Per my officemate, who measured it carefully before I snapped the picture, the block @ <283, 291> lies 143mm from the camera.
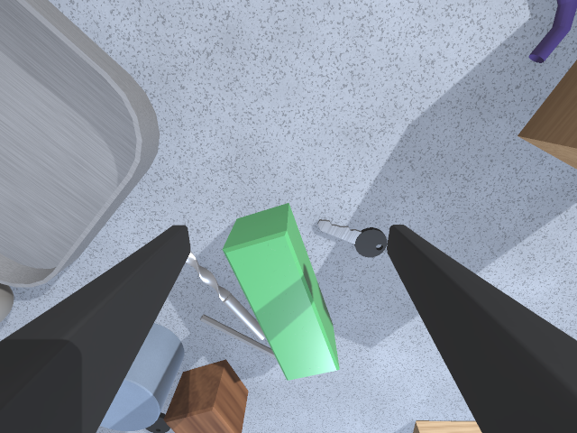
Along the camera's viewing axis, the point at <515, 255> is 174mm out.
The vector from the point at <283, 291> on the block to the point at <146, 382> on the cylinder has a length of 106mm.
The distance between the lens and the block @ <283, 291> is 143mm.
